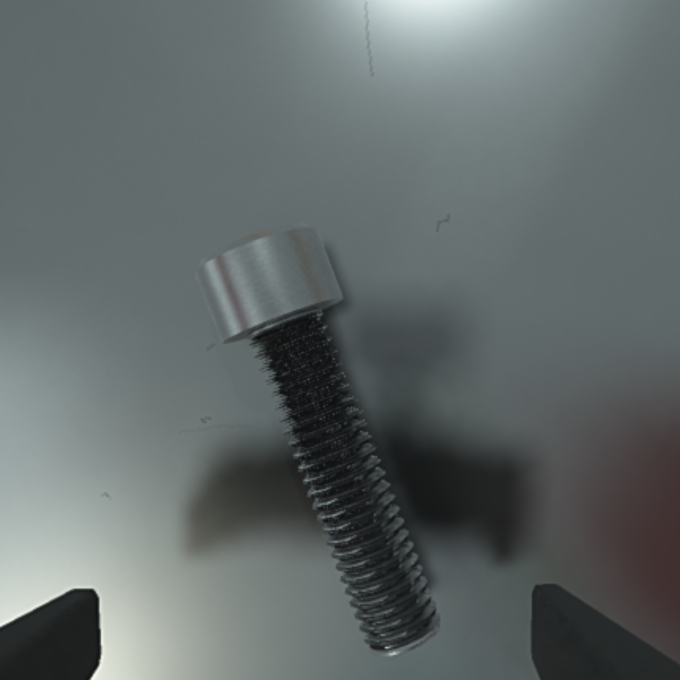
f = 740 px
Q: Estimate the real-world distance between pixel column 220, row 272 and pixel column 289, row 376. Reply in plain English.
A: Straight-line distance, pixel column 220, row 272 to pixel column 289, row 376: 0.028 metres.
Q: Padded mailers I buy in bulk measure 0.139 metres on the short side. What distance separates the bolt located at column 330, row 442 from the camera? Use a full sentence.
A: The bolt located at column 330, row 442 sits 0.171 metres from the camera.
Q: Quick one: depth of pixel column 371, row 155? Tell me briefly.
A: Pixel column 371, row 155 sits 0.193 metres from the camera.
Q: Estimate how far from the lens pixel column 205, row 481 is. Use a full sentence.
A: The range from the camera to pixel column 205, row 481 is 0.197 metres.
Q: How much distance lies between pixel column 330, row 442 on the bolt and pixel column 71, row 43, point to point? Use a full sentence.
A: A string stretched from pixel column 330, row 442 on the bolt to pixel column 71, row 43 would measure 0.124 metres.
